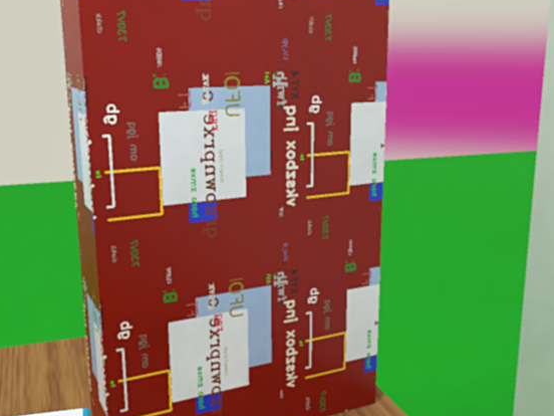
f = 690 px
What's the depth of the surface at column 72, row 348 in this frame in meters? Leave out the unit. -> 0.572
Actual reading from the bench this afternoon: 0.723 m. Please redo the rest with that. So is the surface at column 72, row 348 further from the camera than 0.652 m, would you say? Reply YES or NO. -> YES
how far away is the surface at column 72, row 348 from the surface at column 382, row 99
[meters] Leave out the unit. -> 0.416
